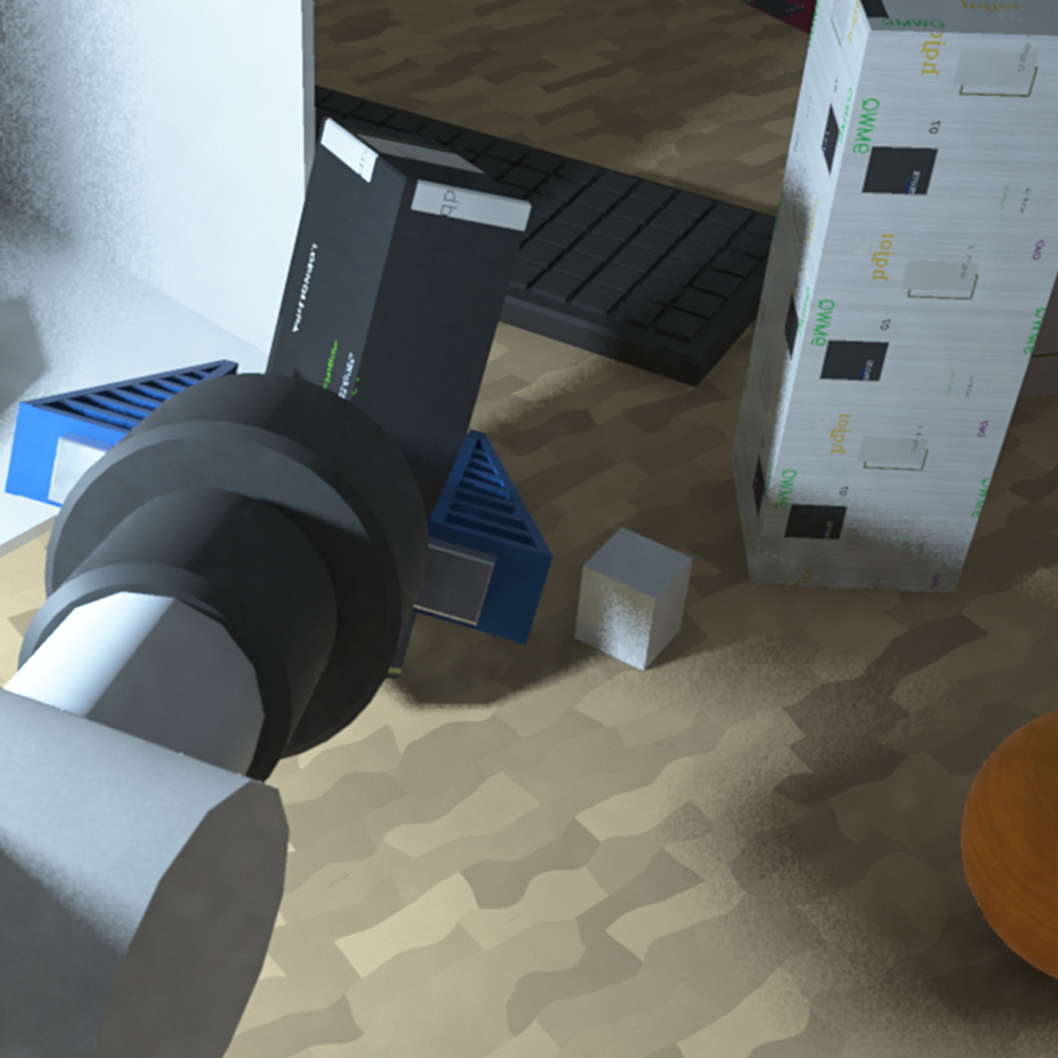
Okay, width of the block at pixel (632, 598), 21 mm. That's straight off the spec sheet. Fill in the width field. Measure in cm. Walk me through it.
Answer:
Physical size = 2.1 cm (as stated)
Answer: 2.1 cm
